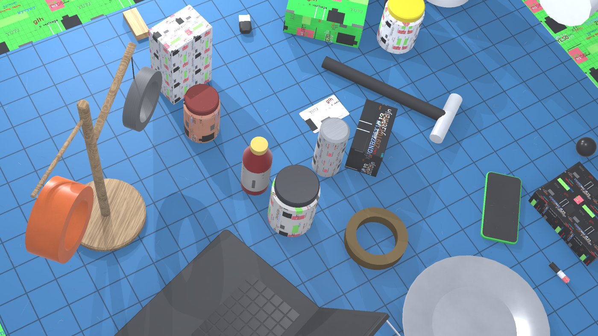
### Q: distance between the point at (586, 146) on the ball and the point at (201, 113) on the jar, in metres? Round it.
0.7 m.

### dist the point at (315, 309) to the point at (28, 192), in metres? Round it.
0.6 m.

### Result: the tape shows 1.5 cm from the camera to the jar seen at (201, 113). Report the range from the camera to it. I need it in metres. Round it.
1.5 cm can't be right. It looks like about 1.5 m.

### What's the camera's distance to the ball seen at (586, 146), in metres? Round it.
1.7 m.

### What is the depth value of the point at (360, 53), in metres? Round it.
1.8 m.

